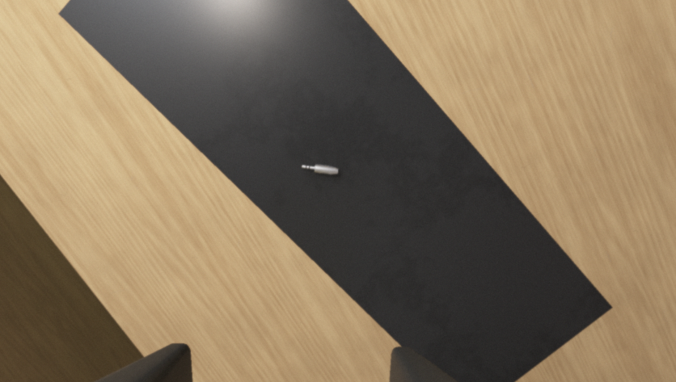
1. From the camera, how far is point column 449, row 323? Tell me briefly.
About 0.453 metres from the camera.
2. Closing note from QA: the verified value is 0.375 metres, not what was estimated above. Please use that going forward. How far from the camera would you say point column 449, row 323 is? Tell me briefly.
It's 0.375 metres.
